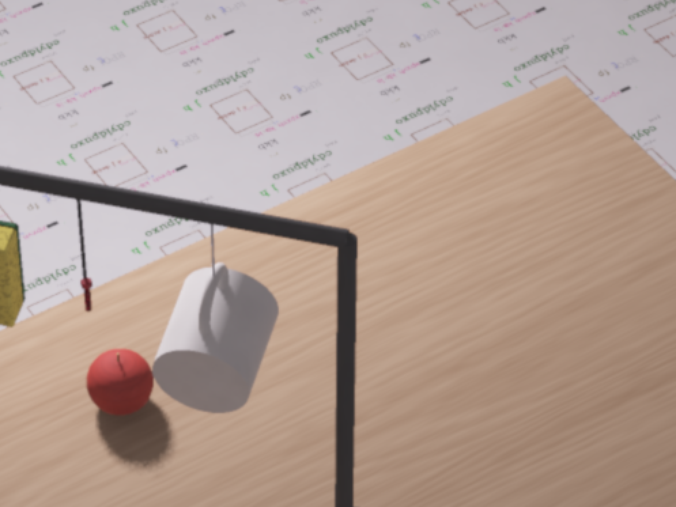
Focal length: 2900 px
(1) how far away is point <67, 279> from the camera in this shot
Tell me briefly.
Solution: I'd estimate 12.5 ft.
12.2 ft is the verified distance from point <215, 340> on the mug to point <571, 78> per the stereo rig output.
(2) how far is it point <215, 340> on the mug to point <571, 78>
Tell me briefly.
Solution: That's given as 12.2 ft.
